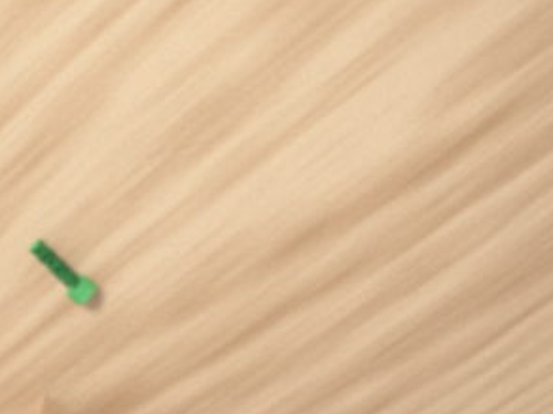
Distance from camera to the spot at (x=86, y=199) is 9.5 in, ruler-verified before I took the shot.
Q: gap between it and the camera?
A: 9.5 in
